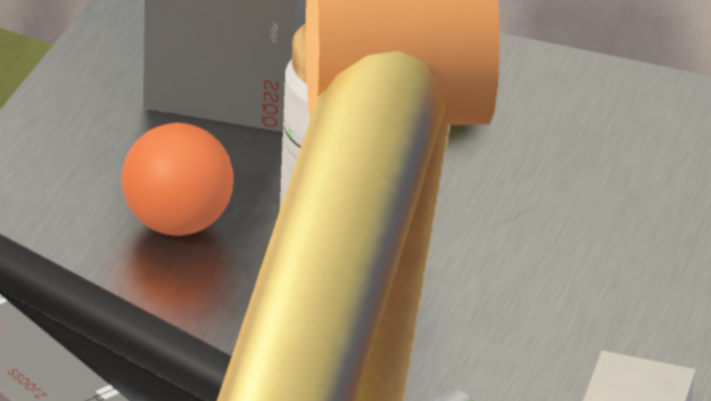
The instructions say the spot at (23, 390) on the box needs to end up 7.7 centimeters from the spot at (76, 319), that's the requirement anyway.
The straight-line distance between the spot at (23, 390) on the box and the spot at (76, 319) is 8.8 centimeters.
